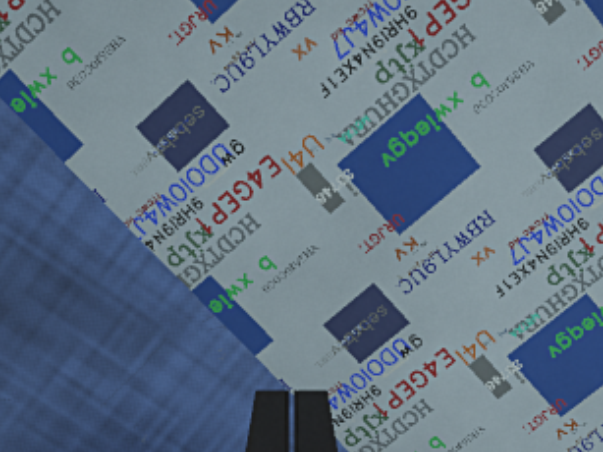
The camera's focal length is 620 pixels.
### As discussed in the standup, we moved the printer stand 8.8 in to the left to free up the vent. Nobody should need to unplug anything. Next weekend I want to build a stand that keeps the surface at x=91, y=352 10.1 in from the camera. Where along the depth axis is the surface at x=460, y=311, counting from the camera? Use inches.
8.6

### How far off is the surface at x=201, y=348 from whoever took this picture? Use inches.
8.7

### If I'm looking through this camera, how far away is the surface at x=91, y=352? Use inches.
8.7

